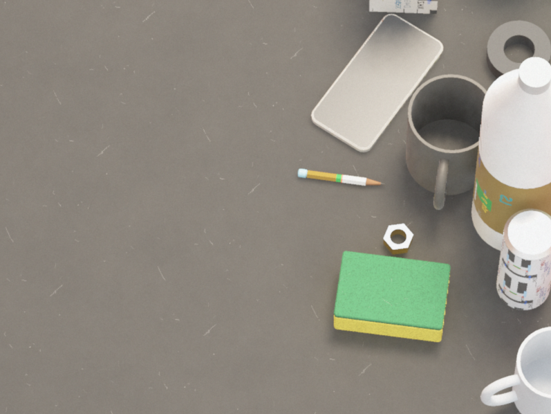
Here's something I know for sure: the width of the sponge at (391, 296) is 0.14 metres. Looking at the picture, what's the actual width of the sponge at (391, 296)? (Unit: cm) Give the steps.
True size ≈ 14.0 cm, as given
There's nothing to calculate: the width is 14.0 cm.
